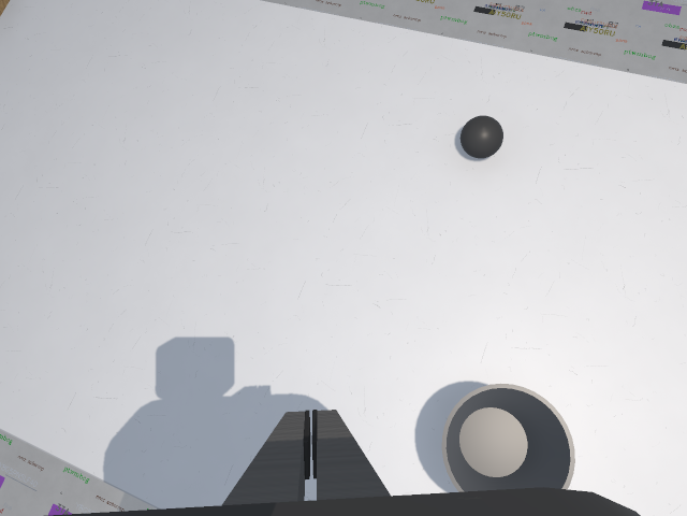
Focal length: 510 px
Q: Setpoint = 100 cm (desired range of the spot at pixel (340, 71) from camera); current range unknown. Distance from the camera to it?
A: 55.8 cm
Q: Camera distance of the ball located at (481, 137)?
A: 46.9 cm
